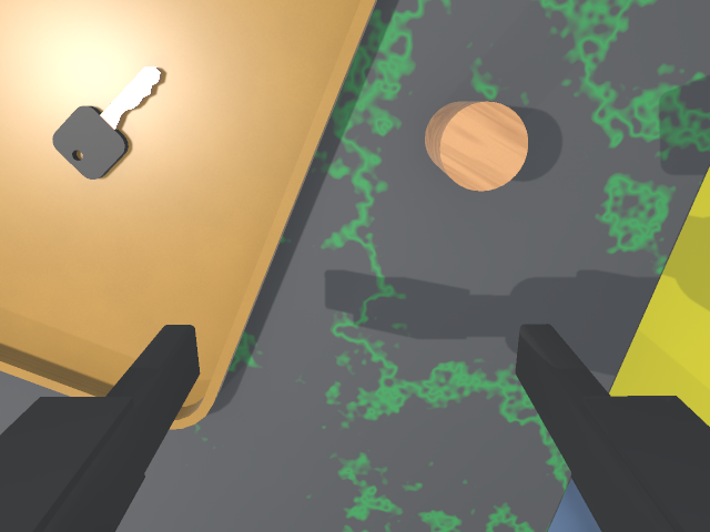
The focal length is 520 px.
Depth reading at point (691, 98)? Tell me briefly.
It's roughly 19.1 cm from the lens.

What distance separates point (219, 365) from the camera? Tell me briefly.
21.4 cm from the camera.

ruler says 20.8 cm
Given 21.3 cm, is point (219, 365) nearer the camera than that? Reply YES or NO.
YES

